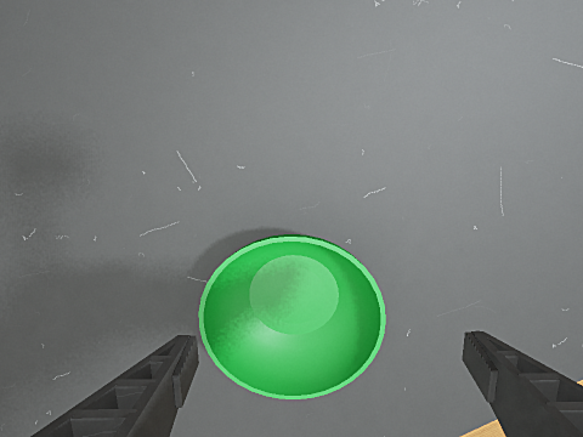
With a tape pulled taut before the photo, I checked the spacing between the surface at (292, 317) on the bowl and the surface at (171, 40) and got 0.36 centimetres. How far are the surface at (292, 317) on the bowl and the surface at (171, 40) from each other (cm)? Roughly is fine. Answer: 0.36 centimetres can't be right. It looks like about 20 centimetres.
